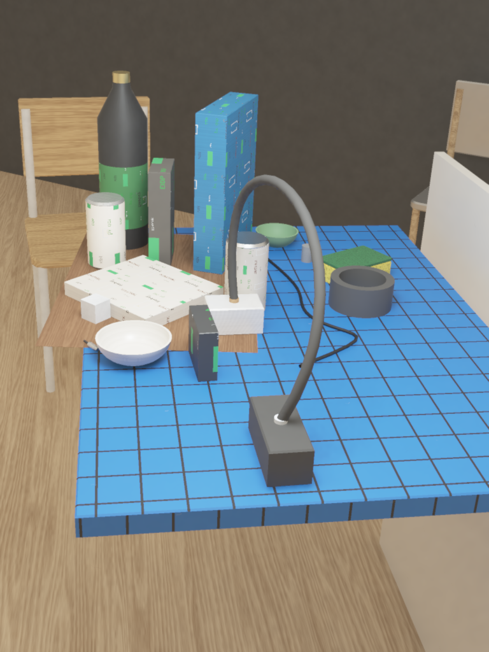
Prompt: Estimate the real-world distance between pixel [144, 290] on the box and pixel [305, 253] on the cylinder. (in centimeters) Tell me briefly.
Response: Somewhere around 33.9 centimeters.

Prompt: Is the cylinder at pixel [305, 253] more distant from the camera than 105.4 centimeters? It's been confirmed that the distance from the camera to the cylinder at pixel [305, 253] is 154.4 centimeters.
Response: yes

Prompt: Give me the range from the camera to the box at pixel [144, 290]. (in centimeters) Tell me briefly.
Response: The camera is 135.4 centimeters from the box at pixel [144, 290].

